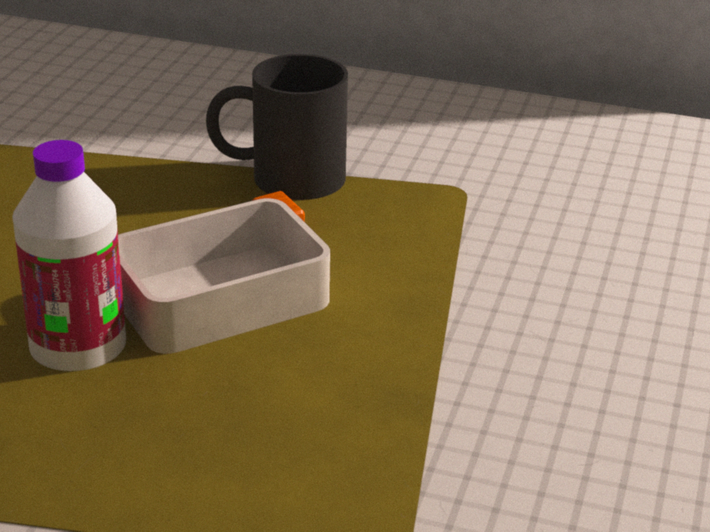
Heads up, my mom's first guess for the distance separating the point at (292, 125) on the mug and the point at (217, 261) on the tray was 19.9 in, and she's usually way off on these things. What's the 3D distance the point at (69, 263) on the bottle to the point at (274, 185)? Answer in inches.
Approximately 10.5 in
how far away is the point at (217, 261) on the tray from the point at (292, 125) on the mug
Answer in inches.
Approximately 4.9 in
